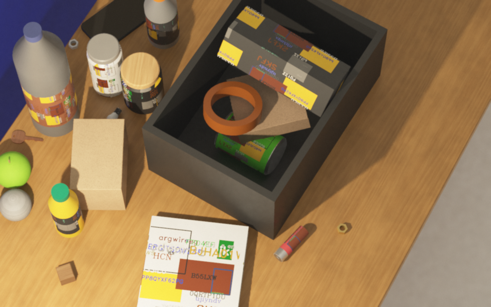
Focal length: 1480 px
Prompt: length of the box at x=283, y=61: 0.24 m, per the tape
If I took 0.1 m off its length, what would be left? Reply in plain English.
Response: Going by the figure you gave, it's 0.14 m.

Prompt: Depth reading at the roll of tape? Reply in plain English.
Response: Depth: 2.8 m.

